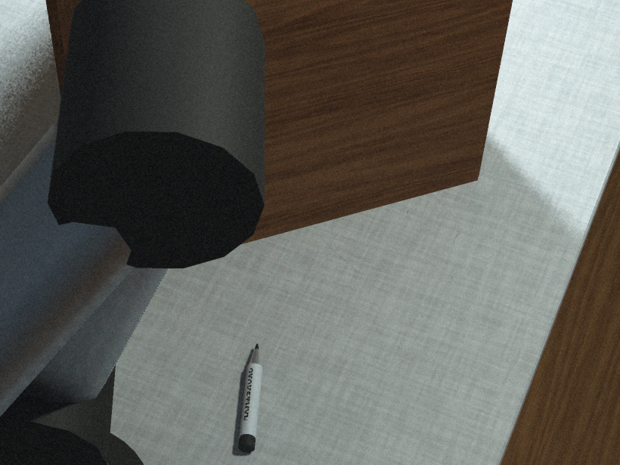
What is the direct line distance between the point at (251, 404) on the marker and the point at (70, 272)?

440 millimeters.

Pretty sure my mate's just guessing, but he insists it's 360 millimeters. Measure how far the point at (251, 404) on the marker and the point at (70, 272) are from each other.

440 millimeters.

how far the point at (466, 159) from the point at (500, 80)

149 millimeters.

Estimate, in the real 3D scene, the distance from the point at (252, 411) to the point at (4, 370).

415 millimeters.

